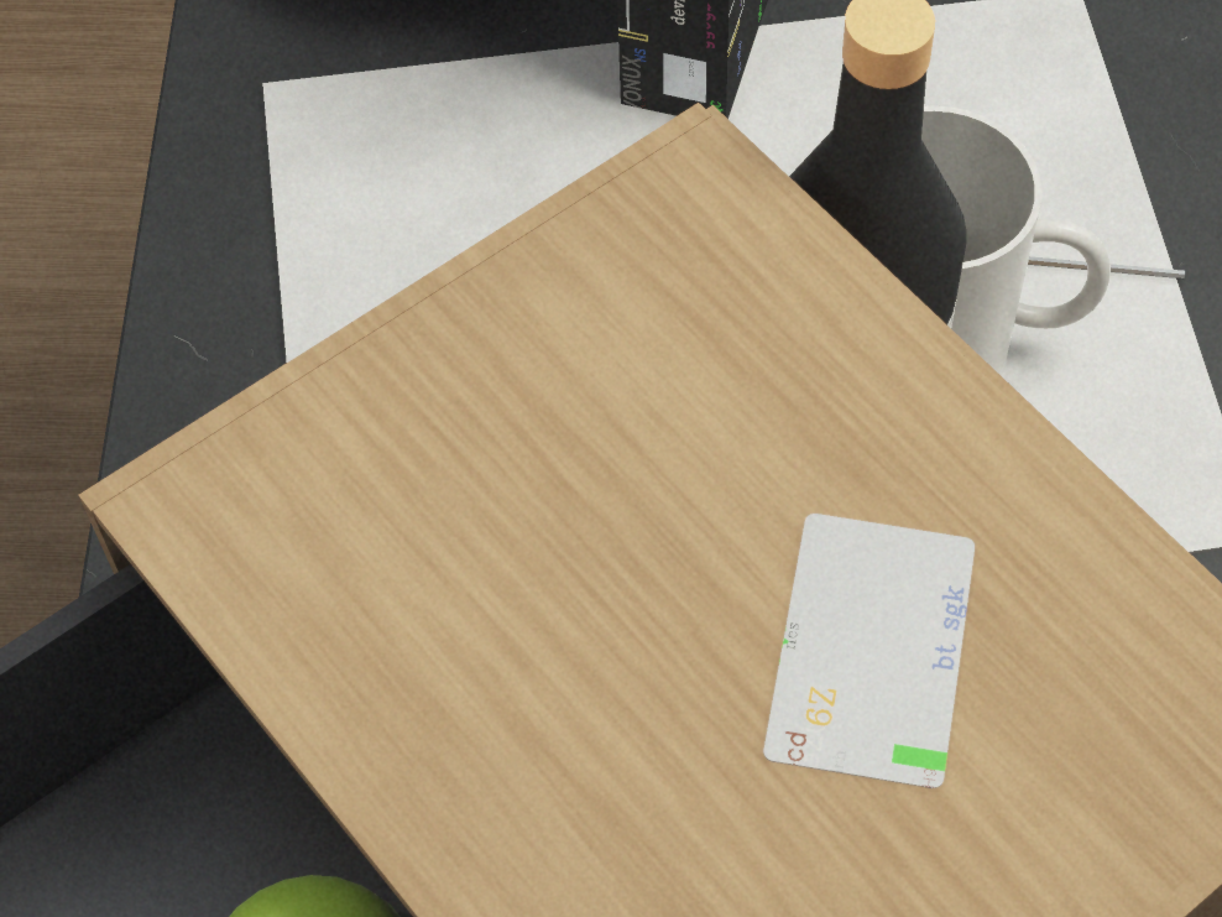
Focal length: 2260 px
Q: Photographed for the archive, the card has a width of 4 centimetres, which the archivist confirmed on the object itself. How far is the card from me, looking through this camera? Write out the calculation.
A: Physical size ≈ 4.0 cm, as given
Edge pixels: (784, 635), (957, 664)
Size in pixels = √((957 − 784)² + (664 − 635)²) = 175 px
Distance from the camera = focal length × physical size ÷ size in pixels = 2260 × 4.0 ÷ 175 = 51.7 cm
